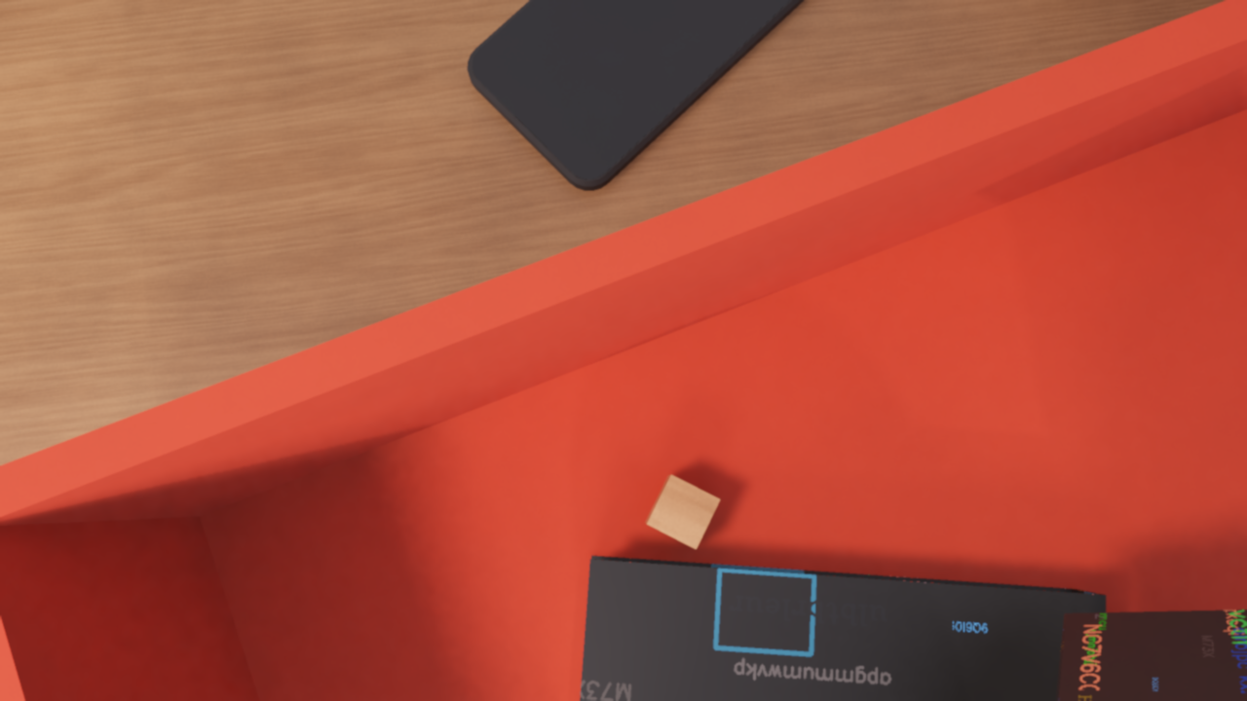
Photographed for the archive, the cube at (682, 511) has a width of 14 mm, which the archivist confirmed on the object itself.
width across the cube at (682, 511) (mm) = 14
